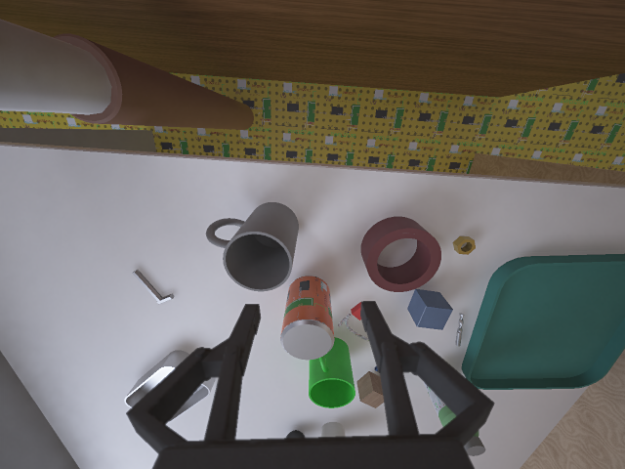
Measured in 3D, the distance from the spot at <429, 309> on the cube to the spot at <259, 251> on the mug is 284 mm.
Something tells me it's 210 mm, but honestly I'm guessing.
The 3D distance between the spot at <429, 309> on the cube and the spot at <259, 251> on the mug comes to 284 mm.
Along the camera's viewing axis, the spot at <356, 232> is 366 mm out.
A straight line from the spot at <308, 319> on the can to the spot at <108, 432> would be 725 mm long.
